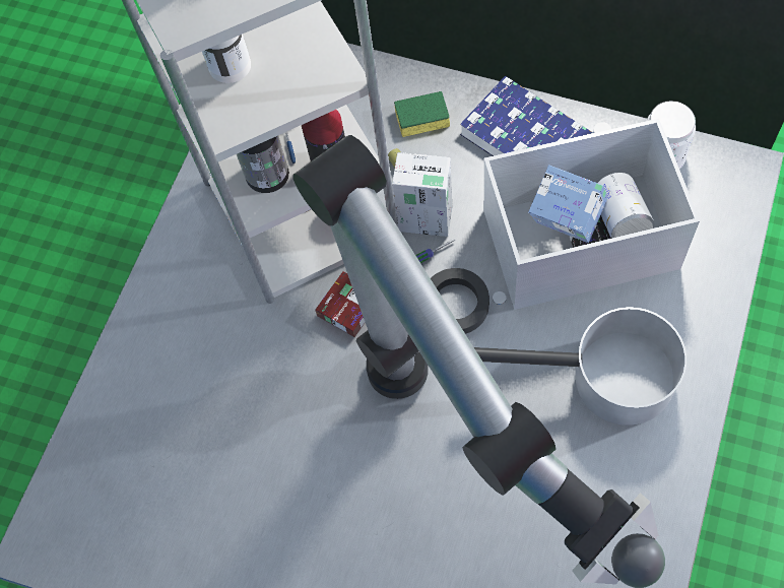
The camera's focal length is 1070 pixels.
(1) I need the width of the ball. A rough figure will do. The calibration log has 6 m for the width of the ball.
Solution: It looks closer to 6 centimeters, so I'd double-check that 6 m.
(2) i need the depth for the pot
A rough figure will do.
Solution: 177 centimeters
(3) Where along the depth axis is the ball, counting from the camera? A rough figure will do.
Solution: 130 centimeters
